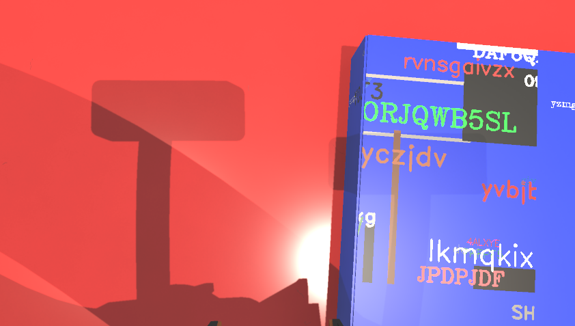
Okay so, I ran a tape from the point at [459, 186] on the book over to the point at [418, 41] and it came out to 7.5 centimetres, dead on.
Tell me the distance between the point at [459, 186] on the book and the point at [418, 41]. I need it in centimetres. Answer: 7.5 centimetres
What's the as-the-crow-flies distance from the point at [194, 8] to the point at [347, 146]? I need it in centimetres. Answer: Approximately 11.9 centimetres
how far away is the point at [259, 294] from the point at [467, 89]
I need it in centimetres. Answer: Approximately 15.2 centimetres
